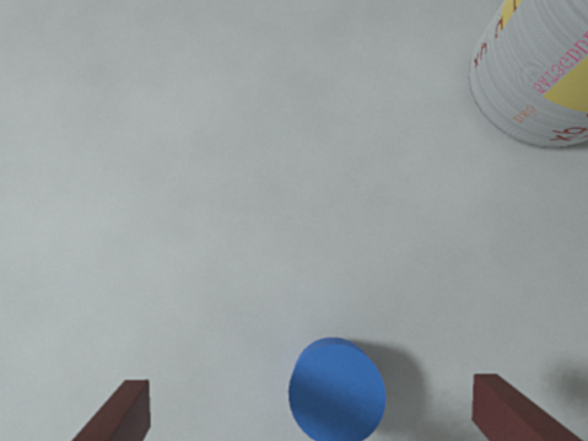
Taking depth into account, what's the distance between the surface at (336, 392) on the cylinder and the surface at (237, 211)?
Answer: roughly 9.6 cm
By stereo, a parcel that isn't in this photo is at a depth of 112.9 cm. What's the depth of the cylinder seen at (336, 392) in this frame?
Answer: roughly 15.1 cm
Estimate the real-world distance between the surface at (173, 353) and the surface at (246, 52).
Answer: roughly 16.3 cm
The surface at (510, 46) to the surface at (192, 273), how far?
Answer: roughly 17.1 cm
